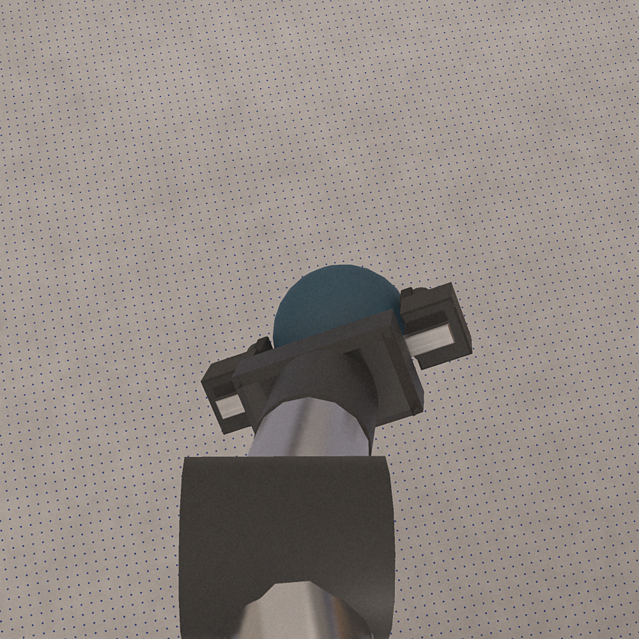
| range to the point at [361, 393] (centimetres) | 41.6 |
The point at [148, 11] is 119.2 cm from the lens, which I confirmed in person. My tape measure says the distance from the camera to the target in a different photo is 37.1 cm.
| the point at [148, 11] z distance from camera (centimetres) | 119.2 |
